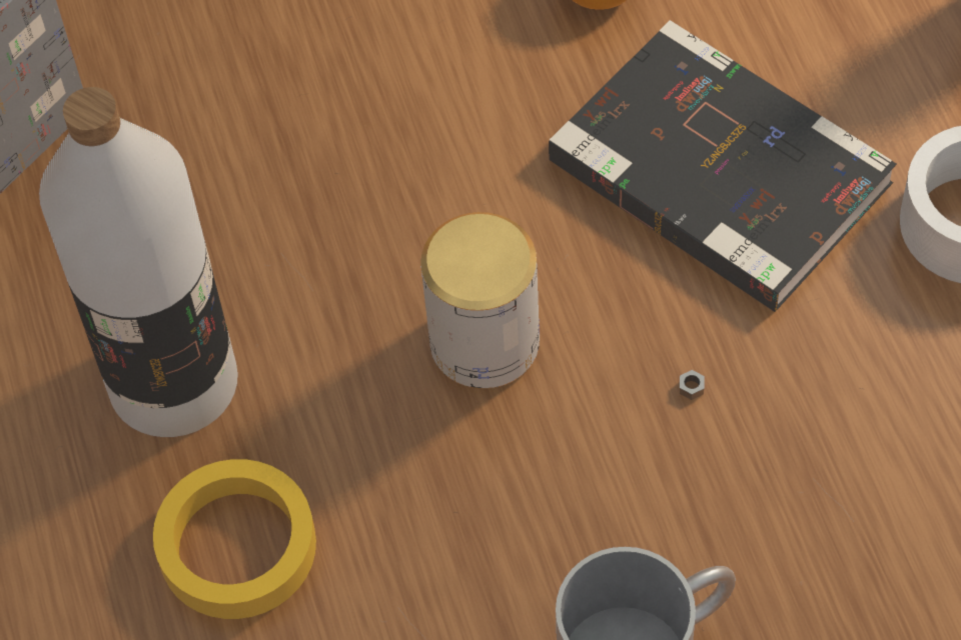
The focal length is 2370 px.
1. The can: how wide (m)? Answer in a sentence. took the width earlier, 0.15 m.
It's 0.15 m, as stated.
